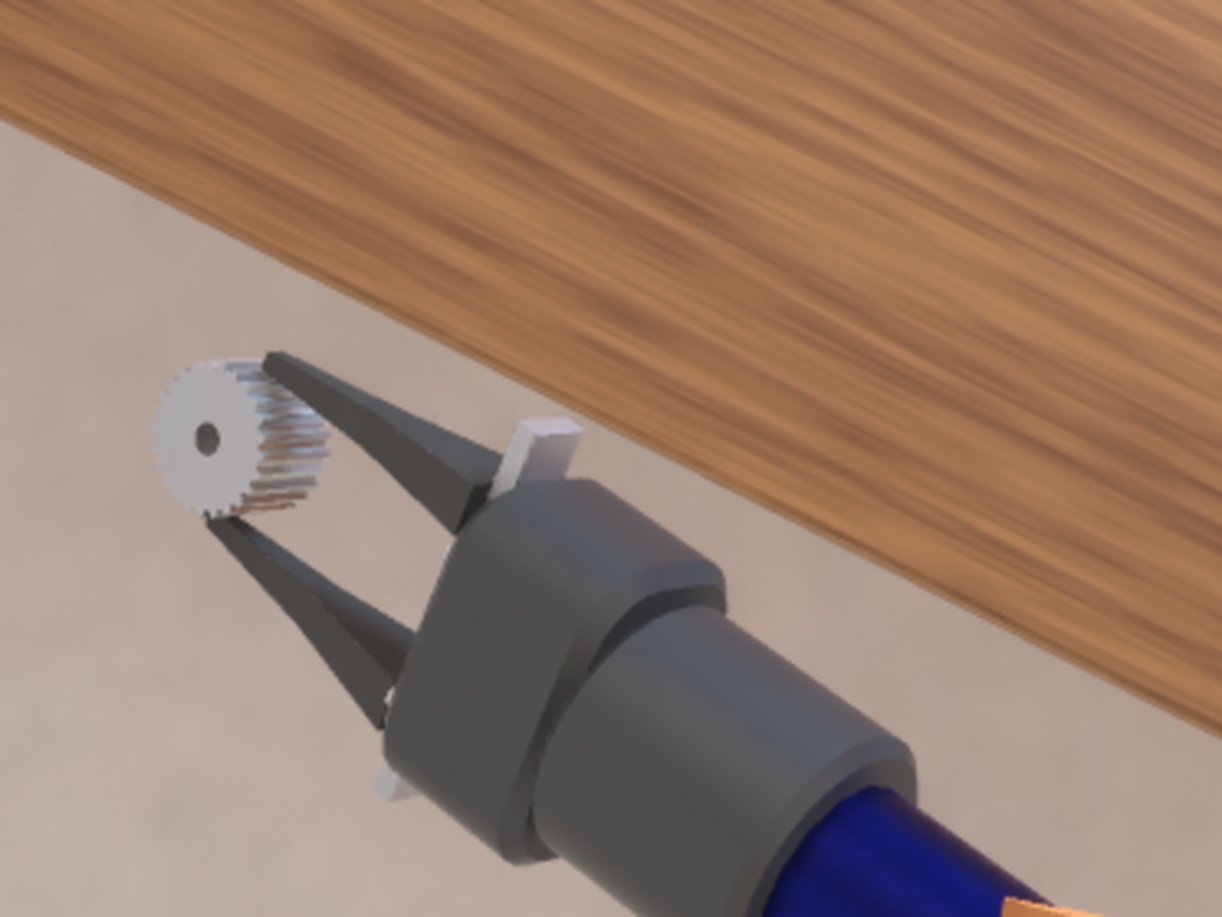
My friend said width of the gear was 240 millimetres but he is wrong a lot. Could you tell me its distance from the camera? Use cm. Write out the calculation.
Real size ≈ 3.8 cm
Opposite edges: (159, 438), (326, 438)
Size in pixels = 326 - 159 = 167 px
Focal length ≈ 3170 px
Distance = focal length * real size / size in pixels = 3170 * 3.8 / 167 = 72.1 cm
